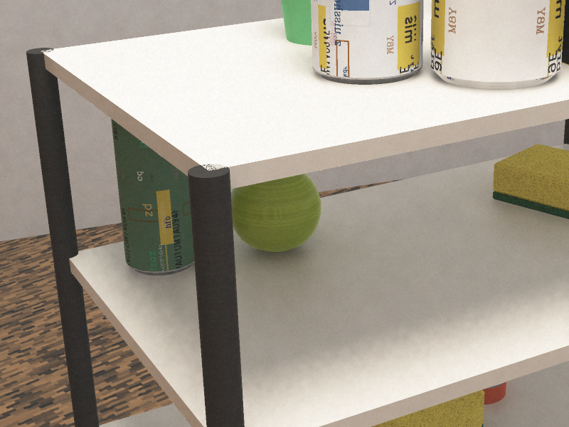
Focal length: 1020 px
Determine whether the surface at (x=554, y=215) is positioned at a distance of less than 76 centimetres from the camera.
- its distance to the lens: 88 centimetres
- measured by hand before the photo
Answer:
No
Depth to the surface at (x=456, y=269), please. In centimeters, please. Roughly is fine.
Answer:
79 centimetres
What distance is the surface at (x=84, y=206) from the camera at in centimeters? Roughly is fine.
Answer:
481 centimetres
